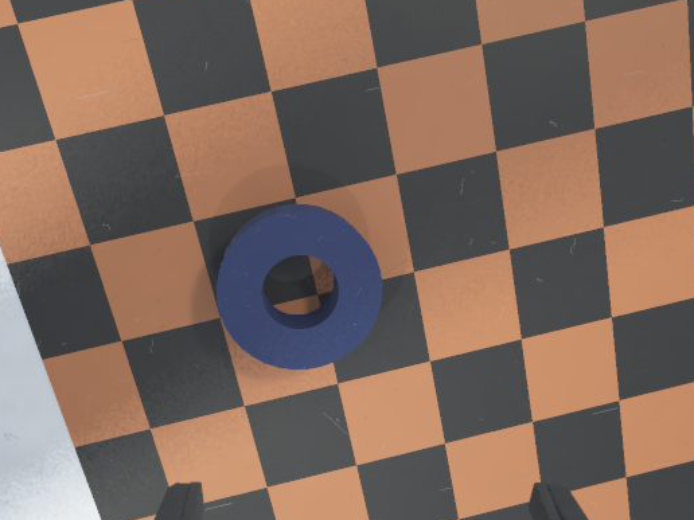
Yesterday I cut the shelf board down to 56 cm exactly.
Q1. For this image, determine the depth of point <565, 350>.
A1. 28 cm

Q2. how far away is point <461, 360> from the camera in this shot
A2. 27.4 cm

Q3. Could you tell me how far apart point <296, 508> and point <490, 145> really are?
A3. 19.5 cm

